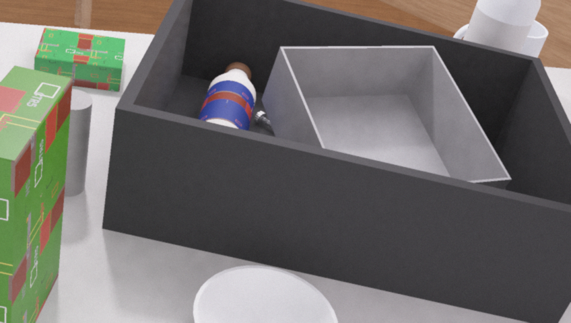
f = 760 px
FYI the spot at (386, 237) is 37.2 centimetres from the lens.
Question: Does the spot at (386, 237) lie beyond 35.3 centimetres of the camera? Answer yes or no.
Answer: yes

